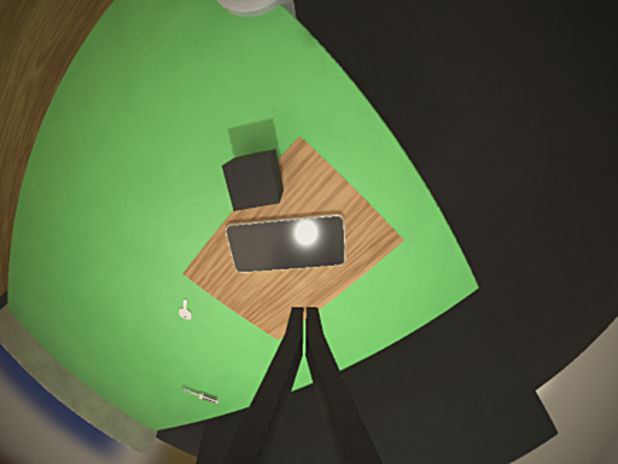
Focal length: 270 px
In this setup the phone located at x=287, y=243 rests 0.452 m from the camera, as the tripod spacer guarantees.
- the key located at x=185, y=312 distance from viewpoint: 0.536 m
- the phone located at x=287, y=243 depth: 0.452 m
